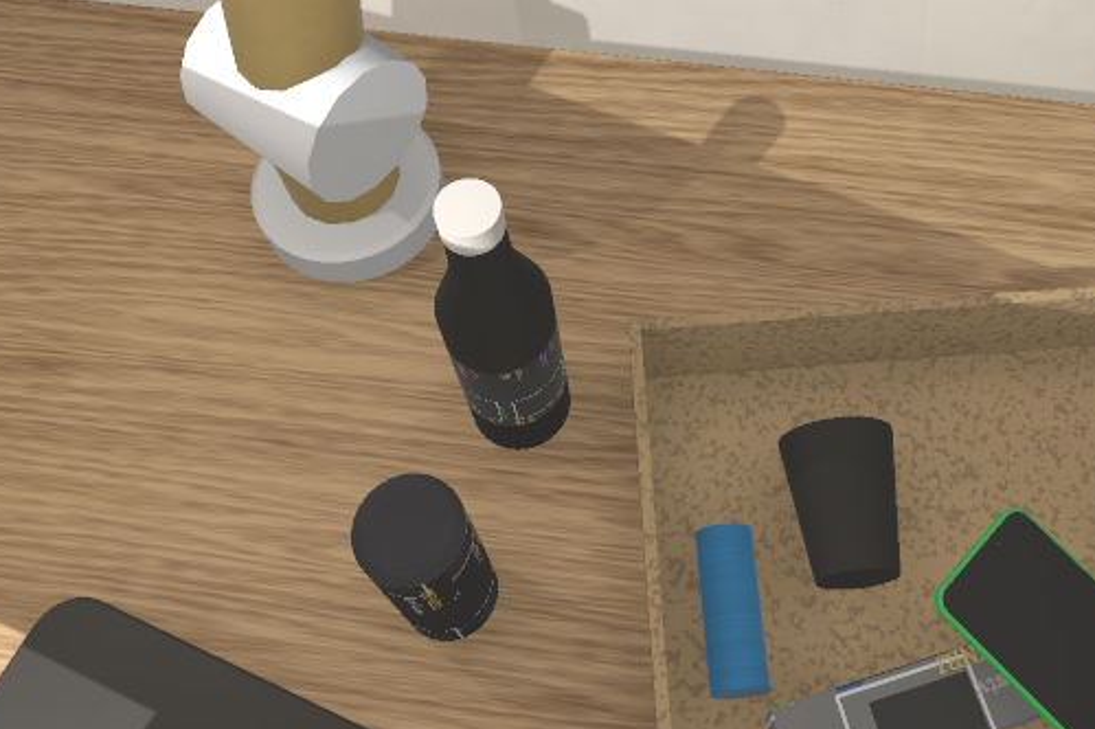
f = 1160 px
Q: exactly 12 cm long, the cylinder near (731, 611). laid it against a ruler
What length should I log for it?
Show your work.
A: Physical size ≈ 12.0 cm (given)
There's nothing to calculate: the length is 12.0 cm.
